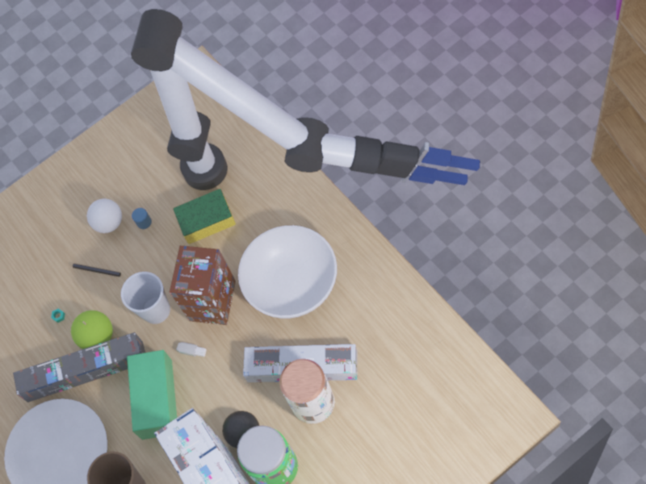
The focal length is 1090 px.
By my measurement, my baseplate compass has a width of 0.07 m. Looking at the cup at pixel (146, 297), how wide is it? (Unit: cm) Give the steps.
Depth ≈ 172.0 cm
Opposite edges: (128, 278), (167, 316)
Apparent size = √((167 − 128)² + (316 − 278)²) = 54 px
Real size = depth × apparent size ÷ focal length = 172.0 × 54 ÷ 1090 = 8.5 cm
